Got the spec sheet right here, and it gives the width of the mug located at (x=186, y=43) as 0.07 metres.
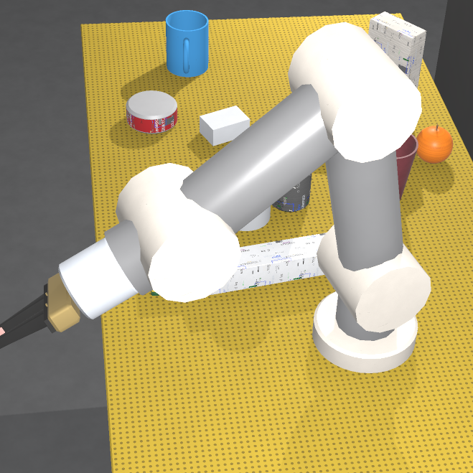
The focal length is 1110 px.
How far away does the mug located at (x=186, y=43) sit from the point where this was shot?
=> The camera is 1.83 metres from the mug located at (x=186, y=43).
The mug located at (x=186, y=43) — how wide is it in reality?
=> According to the information above, 0.07 metres.
